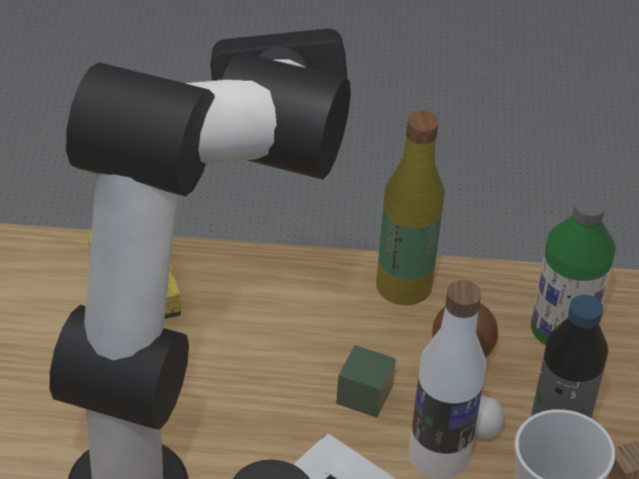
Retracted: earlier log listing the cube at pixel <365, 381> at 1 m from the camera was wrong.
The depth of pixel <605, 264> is 1.67 m.
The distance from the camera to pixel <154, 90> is 1.31 m.
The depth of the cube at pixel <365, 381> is 1.65 m.
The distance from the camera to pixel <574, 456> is 1.58 m.
